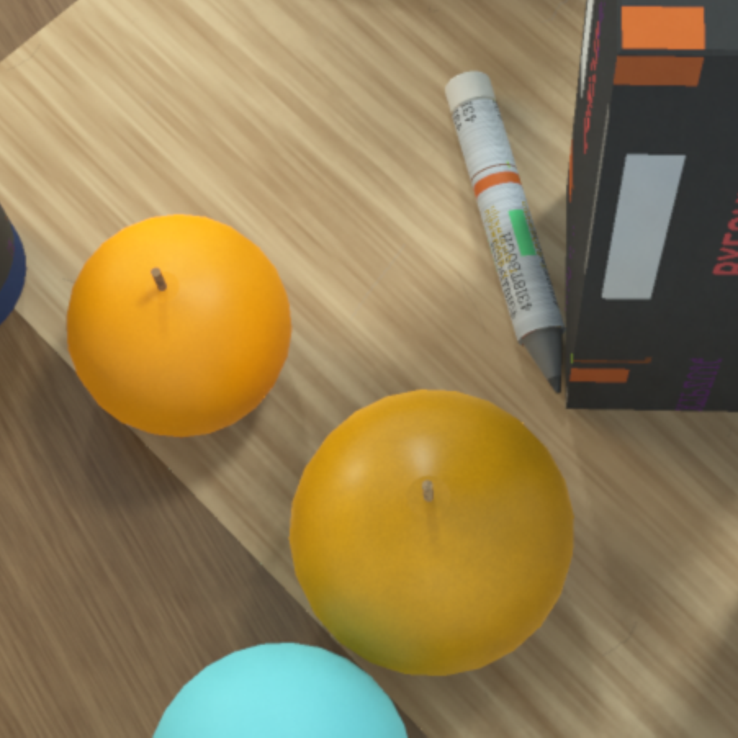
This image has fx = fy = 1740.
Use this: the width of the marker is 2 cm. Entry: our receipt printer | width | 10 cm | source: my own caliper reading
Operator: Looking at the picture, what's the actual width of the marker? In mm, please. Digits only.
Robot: 20
